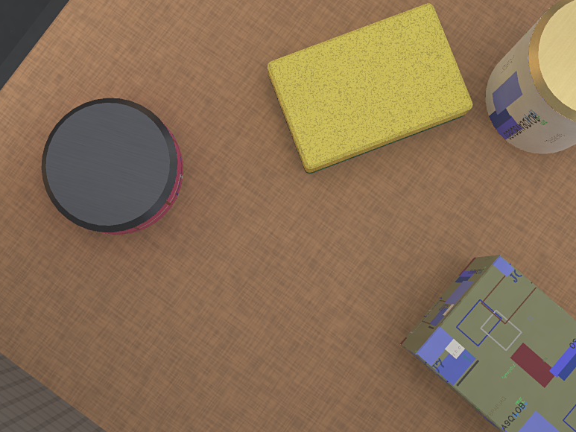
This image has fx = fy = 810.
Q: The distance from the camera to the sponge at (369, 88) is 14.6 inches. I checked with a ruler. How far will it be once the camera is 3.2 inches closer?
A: That would be 11.4 inches.
